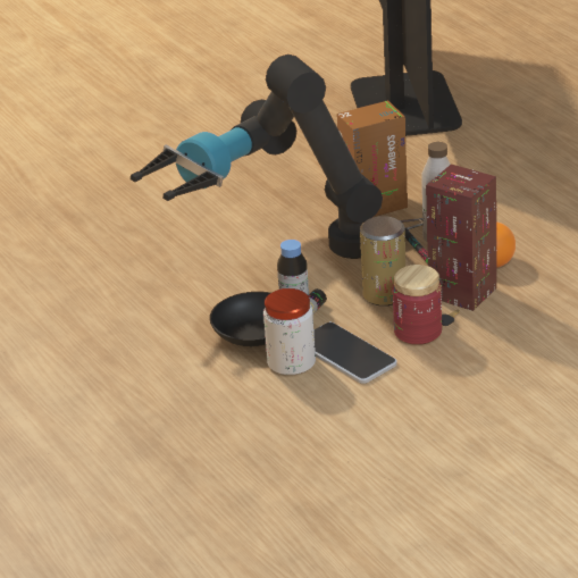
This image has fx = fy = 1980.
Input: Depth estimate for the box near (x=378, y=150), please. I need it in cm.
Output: Roughly 311 cm
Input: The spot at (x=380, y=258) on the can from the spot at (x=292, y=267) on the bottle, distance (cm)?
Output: Roughly 13 cm
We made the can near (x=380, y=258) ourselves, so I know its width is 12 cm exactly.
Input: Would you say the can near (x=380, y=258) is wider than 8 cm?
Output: Yes
